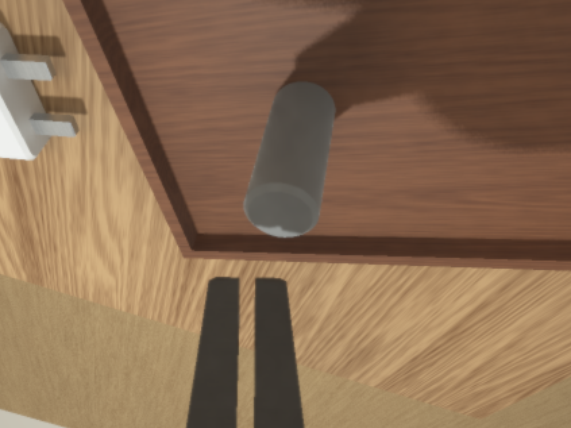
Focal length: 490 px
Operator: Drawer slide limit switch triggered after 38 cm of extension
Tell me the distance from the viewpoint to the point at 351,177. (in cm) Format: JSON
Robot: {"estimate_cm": 17.5}
